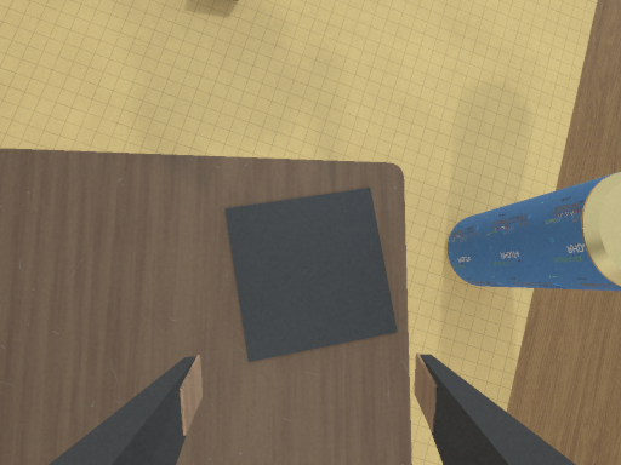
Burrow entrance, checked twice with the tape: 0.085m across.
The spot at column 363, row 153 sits 0.3m from the camera.
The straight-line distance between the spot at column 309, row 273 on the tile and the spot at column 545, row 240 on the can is 0.145m.
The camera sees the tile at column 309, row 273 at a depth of 0.281m.
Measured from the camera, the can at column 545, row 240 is 0.194m away.
